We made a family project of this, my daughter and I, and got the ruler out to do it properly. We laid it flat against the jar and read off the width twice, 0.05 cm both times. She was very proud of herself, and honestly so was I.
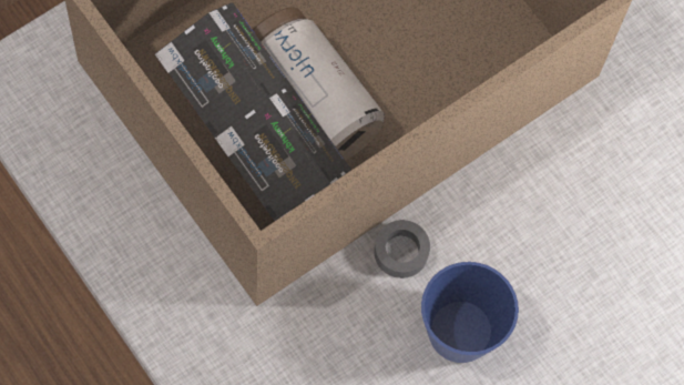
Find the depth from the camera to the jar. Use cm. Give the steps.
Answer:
0.05 cm can't be right, so I'll go by the picture.
Real size ≈ 5.3 cm
Edges: (298, 94), (343, 62)
Size in the image = √((343 - 298)² + (94 - 62)²) = 55 px
Focal length ≈ 1940 px
Distance = focal length × real size / size in the image = 1940 × 5.3 / 55 = 186.9 cm
